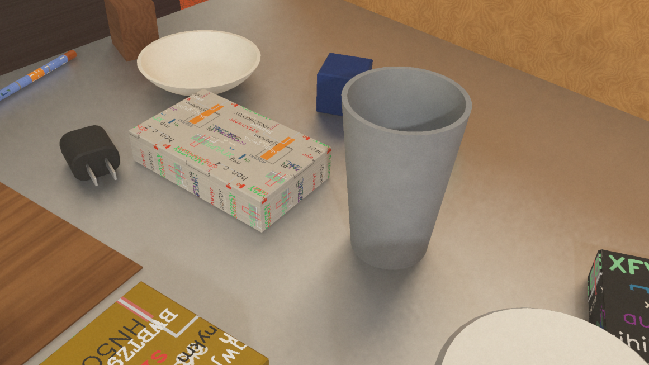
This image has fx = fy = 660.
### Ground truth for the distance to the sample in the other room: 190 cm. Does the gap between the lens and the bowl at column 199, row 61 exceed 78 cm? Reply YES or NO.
NO.

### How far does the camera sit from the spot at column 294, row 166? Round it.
42 cm.

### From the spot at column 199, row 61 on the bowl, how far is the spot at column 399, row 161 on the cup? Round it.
30 cm.

